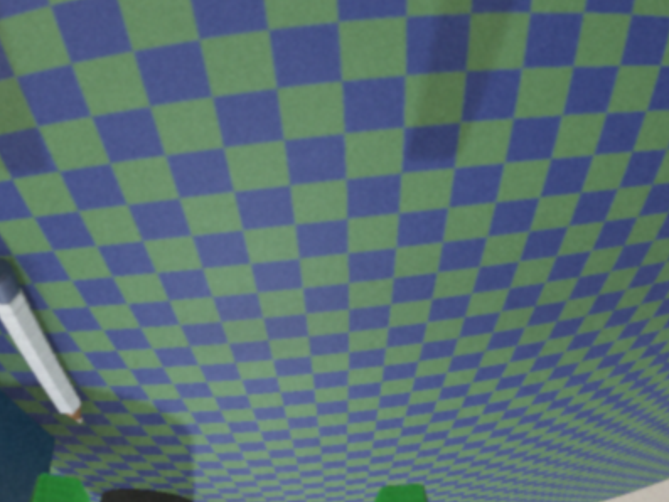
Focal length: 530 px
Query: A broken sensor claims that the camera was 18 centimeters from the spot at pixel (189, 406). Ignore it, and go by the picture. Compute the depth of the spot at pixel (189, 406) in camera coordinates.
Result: 18.9 centimeters
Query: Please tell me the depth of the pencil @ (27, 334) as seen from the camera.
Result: 13.1 centimeters
